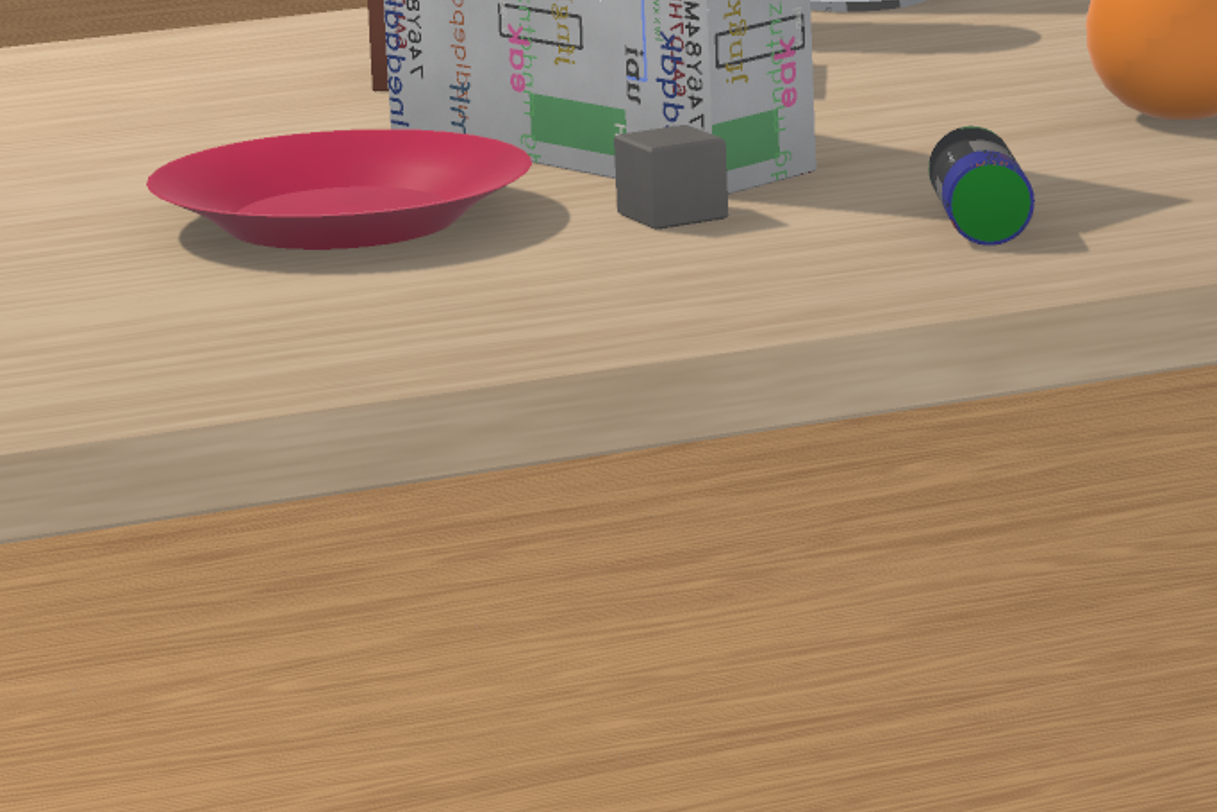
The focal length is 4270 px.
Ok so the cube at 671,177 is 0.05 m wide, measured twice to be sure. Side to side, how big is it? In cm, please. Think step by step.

Physical size ≈ 5.0 cm (from the question)
So the width is 5.0 cm.
